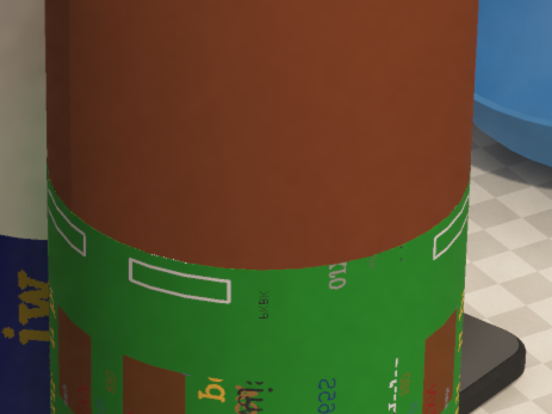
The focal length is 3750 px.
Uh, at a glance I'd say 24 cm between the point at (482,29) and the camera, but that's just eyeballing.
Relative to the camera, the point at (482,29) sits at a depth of 113 cm.
